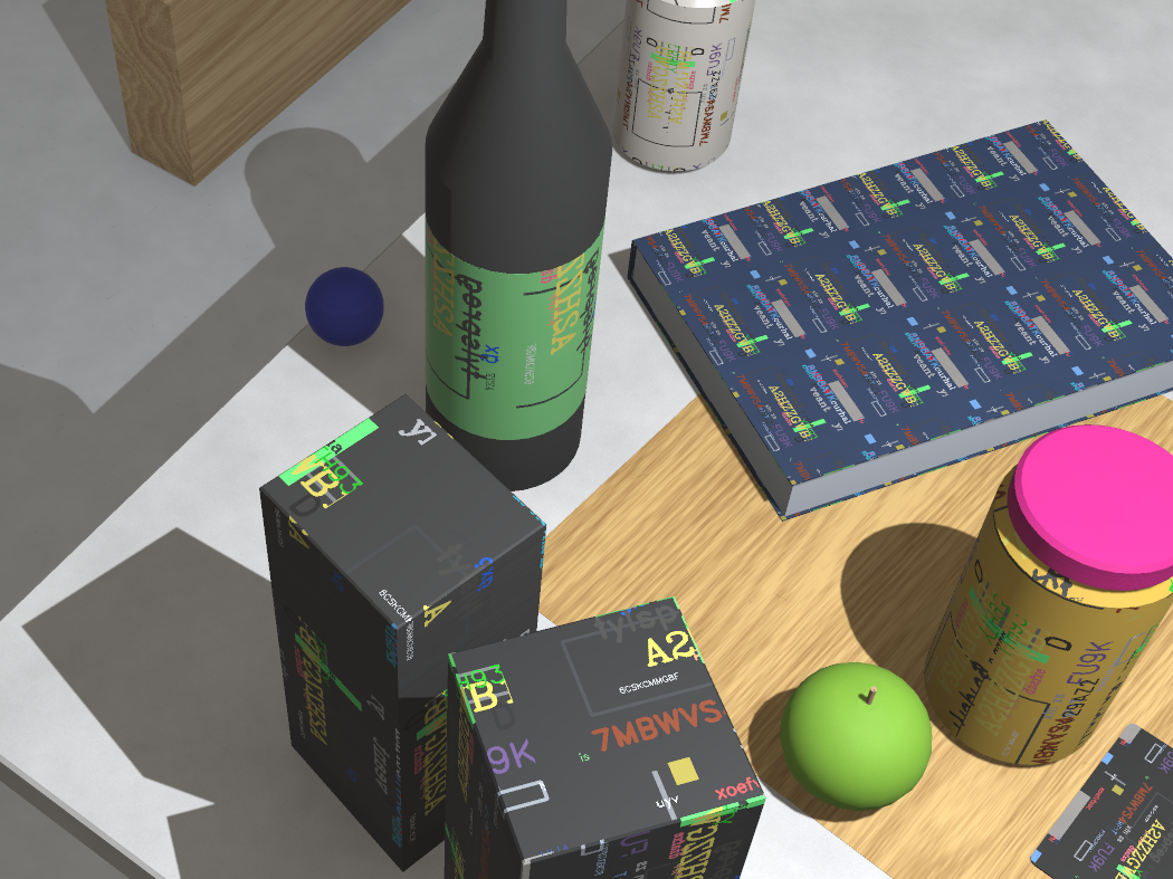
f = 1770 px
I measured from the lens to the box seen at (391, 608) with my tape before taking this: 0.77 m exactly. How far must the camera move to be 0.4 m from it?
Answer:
0.37 m
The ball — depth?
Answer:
1.154 m
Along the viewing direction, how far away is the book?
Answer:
1.152 m
